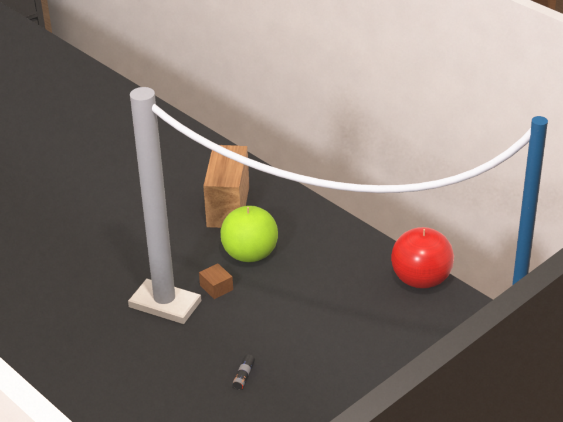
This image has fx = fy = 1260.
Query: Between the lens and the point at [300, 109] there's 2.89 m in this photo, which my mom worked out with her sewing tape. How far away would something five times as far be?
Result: That would be 14.45 m.
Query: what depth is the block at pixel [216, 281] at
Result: It's 2.01 m away.
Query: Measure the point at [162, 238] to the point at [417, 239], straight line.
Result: Straight line: 0.4 m.
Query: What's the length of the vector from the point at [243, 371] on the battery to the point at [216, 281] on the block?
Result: 0.2 m
